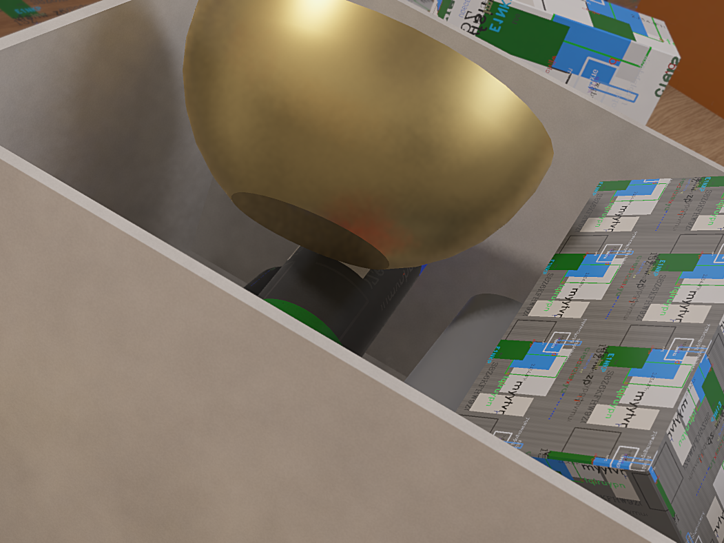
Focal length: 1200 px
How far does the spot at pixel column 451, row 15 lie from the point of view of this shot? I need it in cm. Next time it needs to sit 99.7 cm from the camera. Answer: 76.6
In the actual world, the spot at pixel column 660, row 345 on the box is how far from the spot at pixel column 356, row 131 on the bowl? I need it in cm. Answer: 14.6
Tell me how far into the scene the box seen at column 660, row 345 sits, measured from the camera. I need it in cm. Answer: 46
